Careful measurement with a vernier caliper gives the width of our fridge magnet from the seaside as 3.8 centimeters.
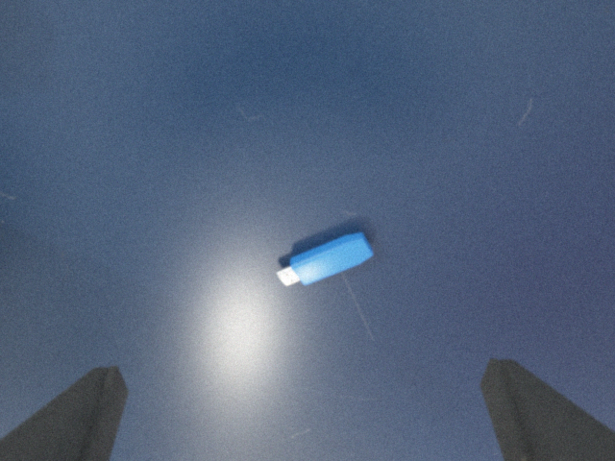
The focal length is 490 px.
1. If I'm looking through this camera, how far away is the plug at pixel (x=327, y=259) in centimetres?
18.3
